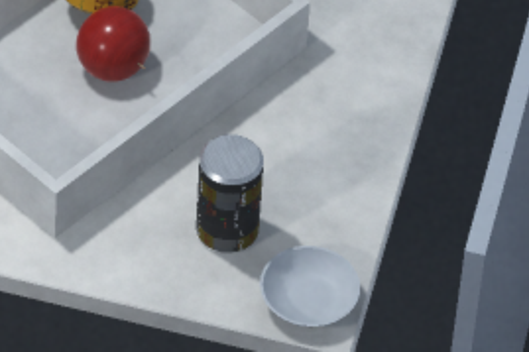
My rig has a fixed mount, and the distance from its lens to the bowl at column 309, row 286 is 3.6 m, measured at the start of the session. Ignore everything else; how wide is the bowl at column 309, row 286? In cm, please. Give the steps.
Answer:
Distance from the camera ≈ 360.0 cm (as stated)
Opposite edges: (260, 286), (358, 286)
Size in pixels = 358 − 260 = 98 px
Focal length ≈ 3880 px
Physical size = distance from the camera × size in pixels ÷ focal length = 360.0 × 98 ÷ 3880 = 9.1 cm
